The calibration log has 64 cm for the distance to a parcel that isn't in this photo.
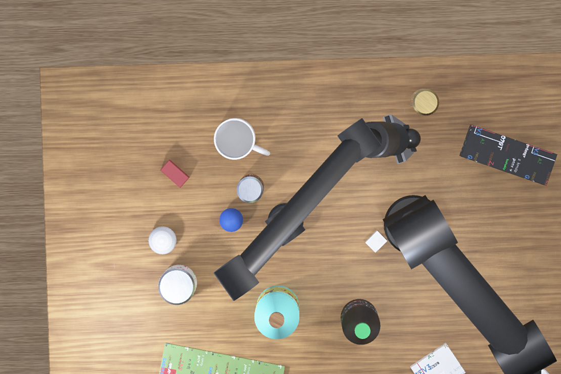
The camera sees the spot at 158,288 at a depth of 538 cm.
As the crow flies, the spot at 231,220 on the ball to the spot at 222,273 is 77 cm.
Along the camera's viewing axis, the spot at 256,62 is 547 cm out.
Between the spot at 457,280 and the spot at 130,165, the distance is 85 cm.
